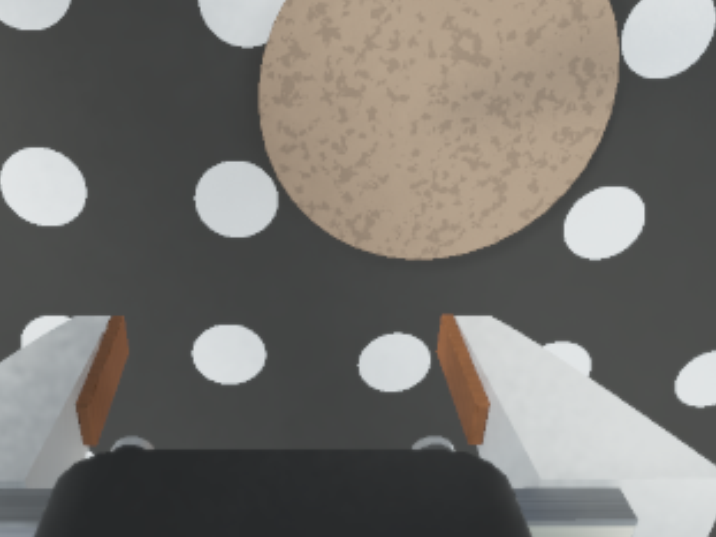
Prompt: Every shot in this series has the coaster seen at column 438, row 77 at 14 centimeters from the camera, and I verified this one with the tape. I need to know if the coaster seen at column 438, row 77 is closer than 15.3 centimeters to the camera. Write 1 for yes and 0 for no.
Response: 1

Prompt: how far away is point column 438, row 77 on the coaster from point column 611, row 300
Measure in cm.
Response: 7.7 centimeters

